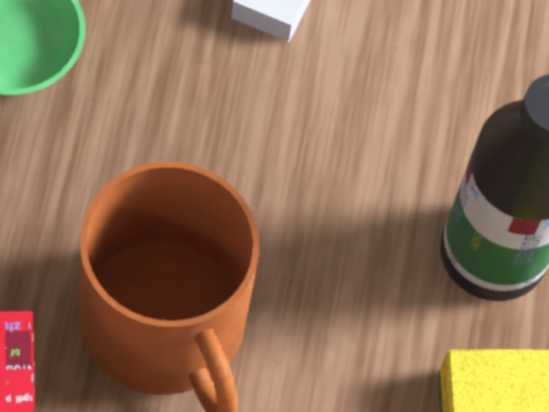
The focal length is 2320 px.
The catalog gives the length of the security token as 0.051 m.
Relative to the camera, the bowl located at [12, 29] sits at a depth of 1.261 m.
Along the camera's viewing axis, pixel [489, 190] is 1.122 m out.
